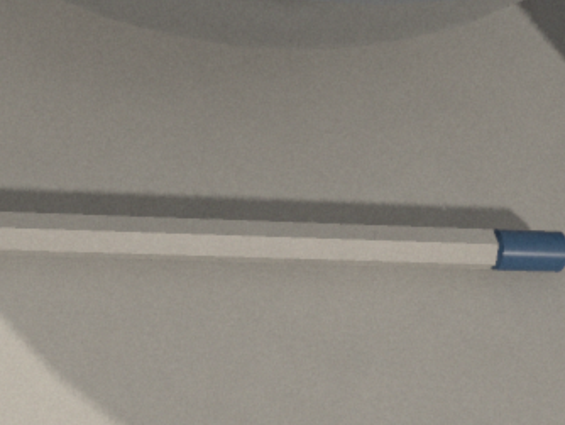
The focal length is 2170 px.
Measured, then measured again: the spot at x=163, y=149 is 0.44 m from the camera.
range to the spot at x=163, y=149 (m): 0.44
